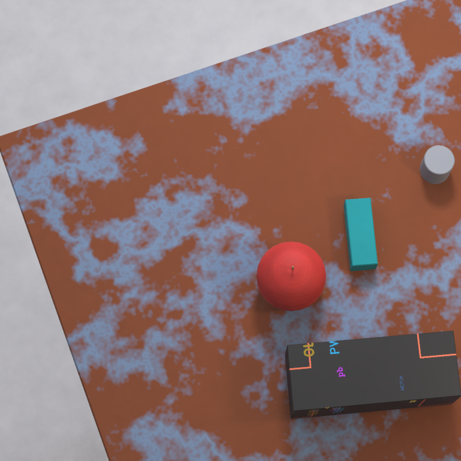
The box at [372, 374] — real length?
0.19 meters
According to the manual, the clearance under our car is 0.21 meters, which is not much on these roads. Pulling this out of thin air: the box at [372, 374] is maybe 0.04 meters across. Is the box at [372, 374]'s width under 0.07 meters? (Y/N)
N
